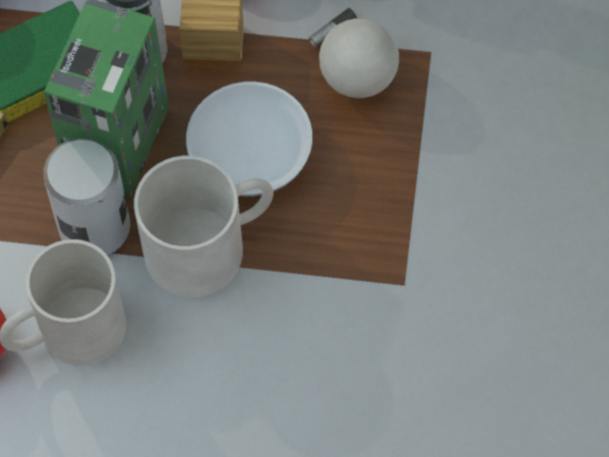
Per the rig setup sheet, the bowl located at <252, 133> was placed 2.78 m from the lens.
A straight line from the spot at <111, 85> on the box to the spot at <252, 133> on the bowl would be 0.28 m long.
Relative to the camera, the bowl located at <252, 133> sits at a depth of 2.78 m.
